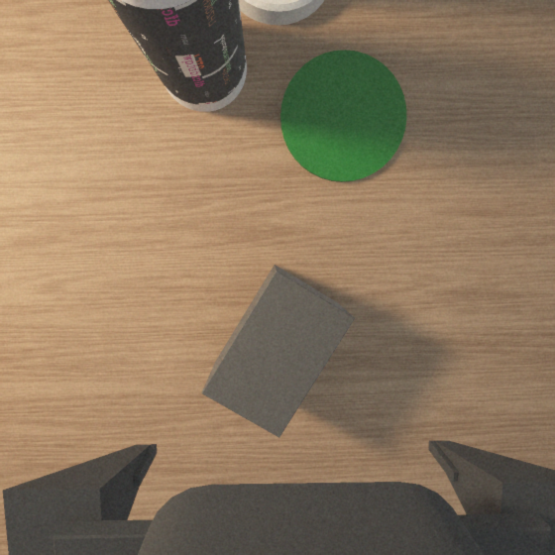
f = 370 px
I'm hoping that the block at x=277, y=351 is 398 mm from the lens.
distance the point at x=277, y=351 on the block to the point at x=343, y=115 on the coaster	187 mm
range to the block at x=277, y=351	238 mm
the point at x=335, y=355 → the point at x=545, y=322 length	179 mm
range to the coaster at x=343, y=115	288 mm
